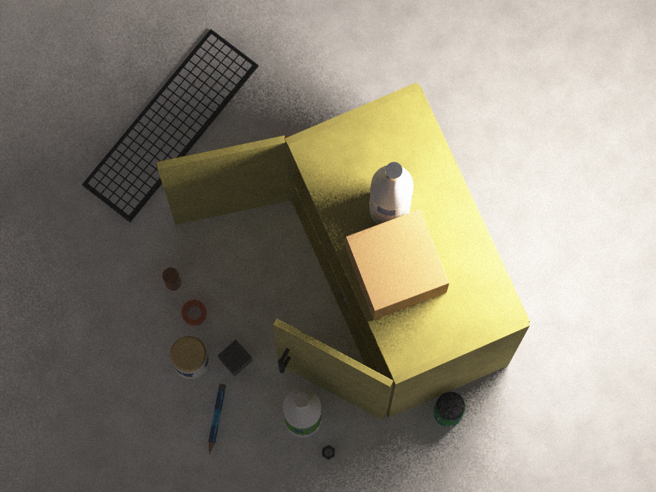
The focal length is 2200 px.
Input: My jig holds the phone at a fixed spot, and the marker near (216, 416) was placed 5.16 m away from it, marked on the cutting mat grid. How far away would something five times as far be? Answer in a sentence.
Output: It works out to 25.8 m.
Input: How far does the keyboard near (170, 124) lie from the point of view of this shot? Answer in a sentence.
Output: The depth at the keyboard near (170, 124) is 5.3 m.
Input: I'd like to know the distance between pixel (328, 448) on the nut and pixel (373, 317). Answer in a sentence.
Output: Taking depth into account, pixel (328, 448) on the nut and pixel (373, 317) are 0.63 m apart.
